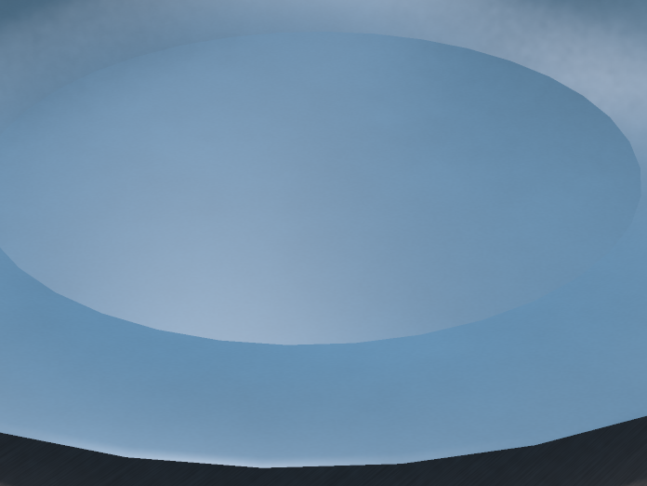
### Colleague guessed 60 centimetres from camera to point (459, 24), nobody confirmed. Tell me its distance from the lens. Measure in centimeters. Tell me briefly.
The depth is 48.3 centimetres.

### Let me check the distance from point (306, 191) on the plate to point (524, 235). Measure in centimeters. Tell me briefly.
Somewhere around 5.2 centimetres.

